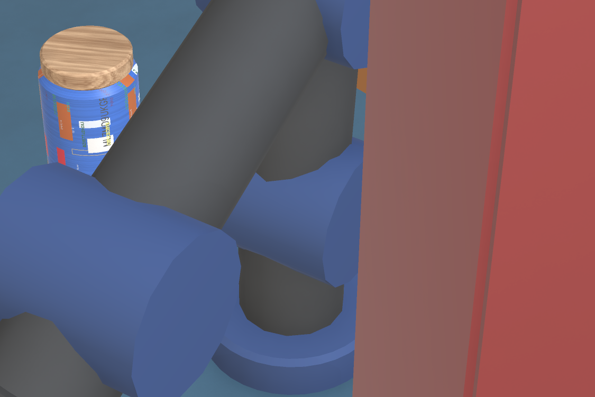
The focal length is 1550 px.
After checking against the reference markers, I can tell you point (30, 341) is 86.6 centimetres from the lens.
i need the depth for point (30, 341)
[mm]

866 millimeters

